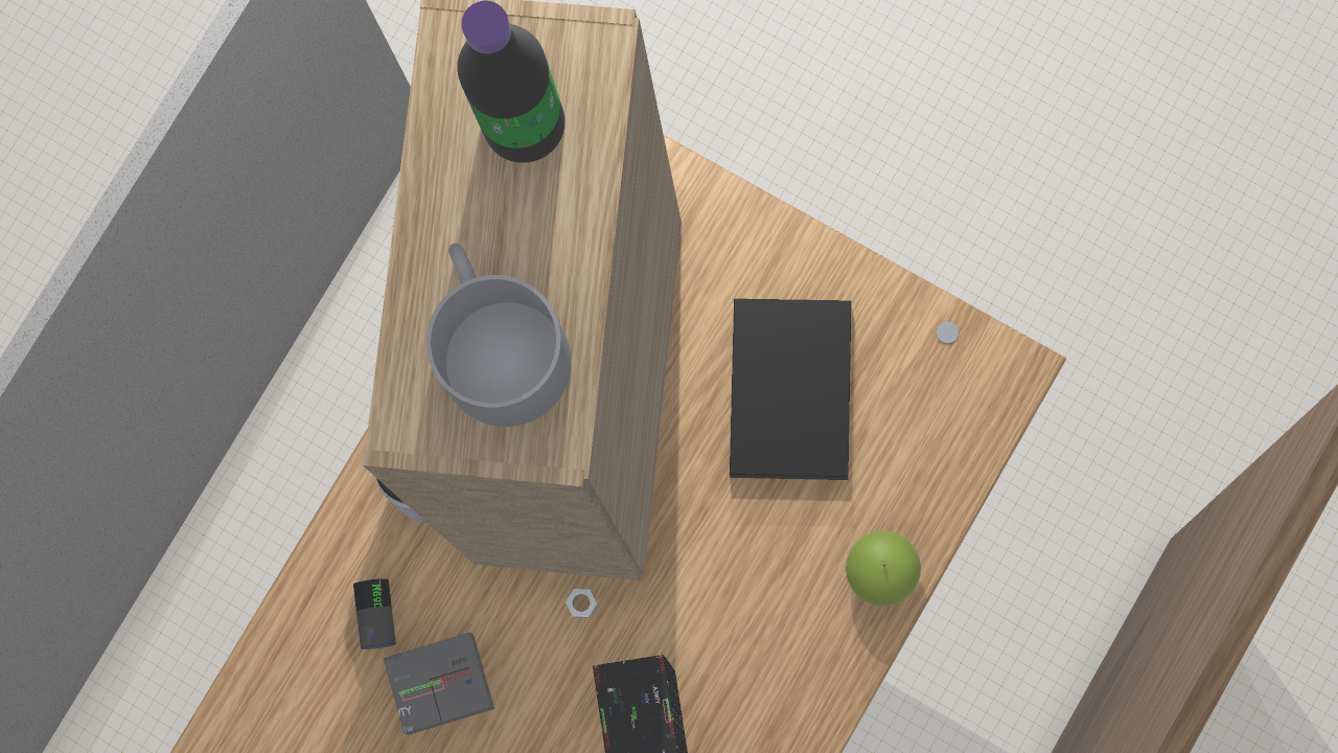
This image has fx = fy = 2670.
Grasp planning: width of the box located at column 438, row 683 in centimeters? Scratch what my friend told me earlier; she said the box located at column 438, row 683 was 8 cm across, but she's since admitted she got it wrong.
roughly 9 cm
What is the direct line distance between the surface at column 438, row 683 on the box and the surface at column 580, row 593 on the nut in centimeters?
roughly 15 cm
